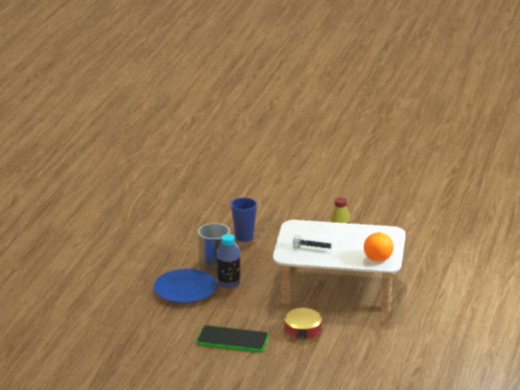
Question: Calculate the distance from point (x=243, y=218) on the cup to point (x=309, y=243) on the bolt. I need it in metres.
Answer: 0.29 m.

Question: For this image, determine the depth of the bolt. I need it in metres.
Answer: 3.51 m.

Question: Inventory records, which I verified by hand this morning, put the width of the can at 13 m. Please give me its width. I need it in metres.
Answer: Roughly 0.08 m. The 13 m figure must have the wrong number or unit.

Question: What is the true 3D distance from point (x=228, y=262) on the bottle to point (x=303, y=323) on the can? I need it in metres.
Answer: 0.27 m.

